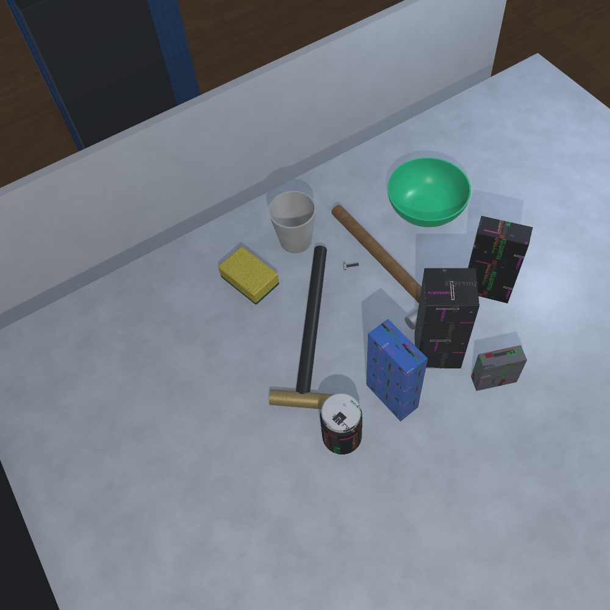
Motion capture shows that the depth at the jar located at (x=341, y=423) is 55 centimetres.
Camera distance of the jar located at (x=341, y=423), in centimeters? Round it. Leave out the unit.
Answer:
55
